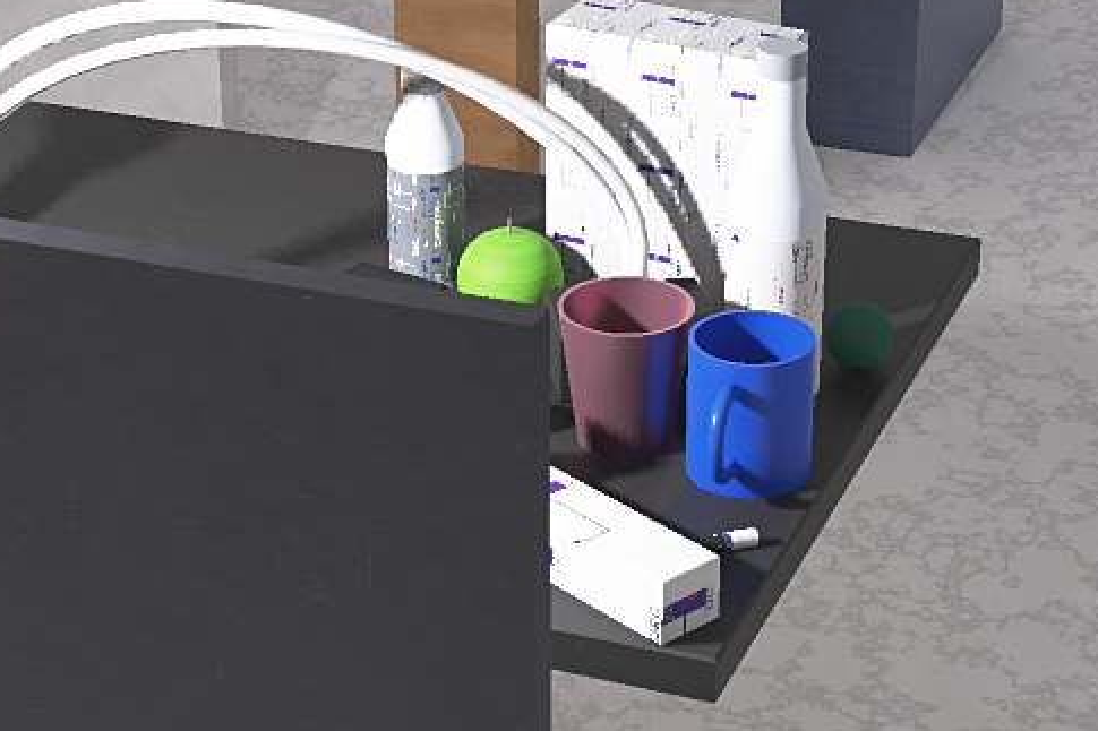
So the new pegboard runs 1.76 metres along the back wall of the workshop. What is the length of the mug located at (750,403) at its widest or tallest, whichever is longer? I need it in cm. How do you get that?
Distance from the camera ≈ 191.9 cm
Endpoints: (750, 311), (750, 496)
Apparent size = 496 - 311 = 185 px
Focal length ≈ 3190 px
Physical size = distance from the camera × apparent size / focal length = 191.9 × 185 / 3190 = 11.1 cm
